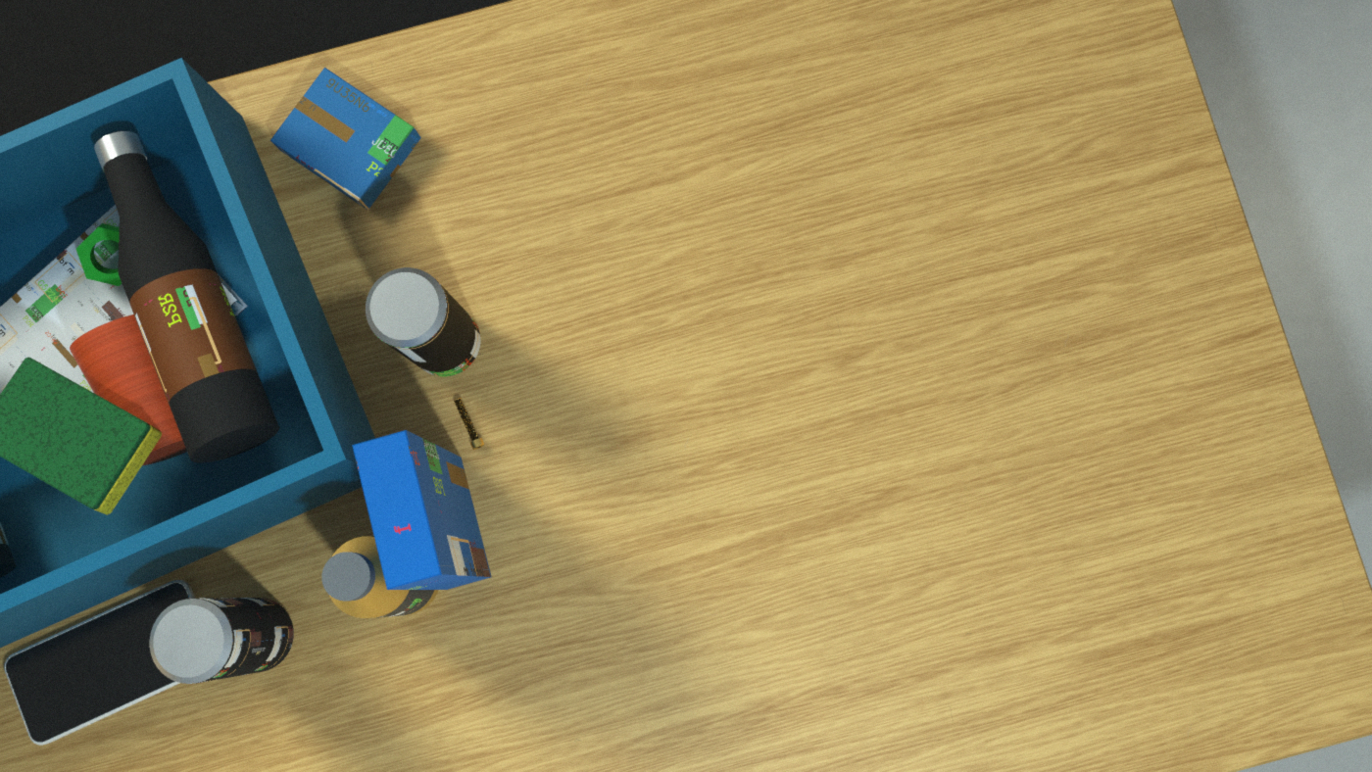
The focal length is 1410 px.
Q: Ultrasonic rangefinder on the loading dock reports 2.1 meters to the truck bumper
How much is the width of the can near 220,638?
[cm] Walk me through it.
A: Depth ≈ 89.4 cm
Endpoints: (220, 597), (223, 678)
Size in the image = √((223 − 220)² + (678 − 597)²) = 81 px
Physical size = depth × size in the image ÷ focal length = 89.4 × 81 ÷ 1410 = 5.1 cm
